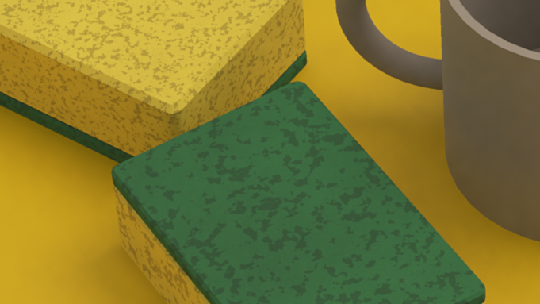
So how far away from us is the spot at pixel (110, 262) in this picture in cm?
113.8
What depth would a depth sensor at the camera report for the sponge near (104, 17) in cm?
115.9
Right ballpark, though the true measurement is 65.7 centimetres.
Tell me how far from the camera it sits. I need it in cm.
65.7
